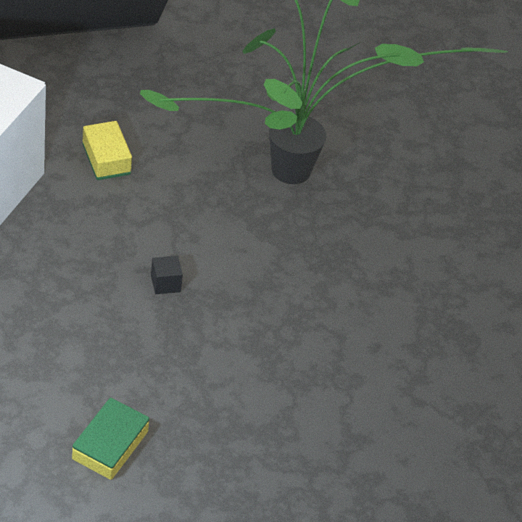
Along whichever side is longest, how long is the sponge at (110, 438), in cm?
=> 10
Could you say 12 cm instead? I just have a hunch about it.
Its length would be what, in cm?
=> 10
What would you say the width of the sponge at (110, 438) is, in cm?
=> 7
